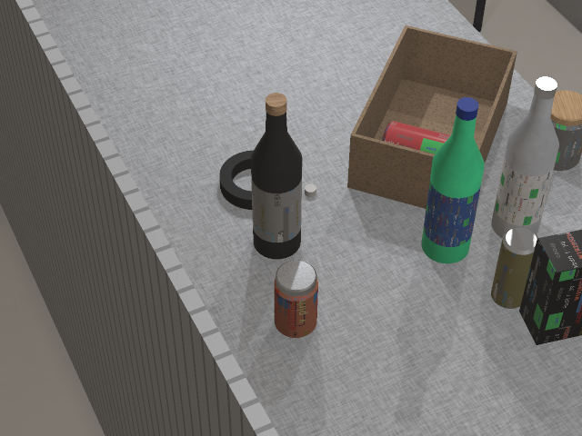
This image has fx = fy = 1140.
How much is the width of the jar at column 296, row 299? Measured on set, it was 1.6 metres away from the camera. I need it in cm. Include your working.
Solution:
Depth ≈ 160.0 cm (from the question)
Endpoints: (274, 298), (317, 298)
Span in the image = 317 − 274 = 43 px
Actual span = depth × span in the image ÷ focal length = 160.0 × 43 ÷ 1140 = 6.0 cm
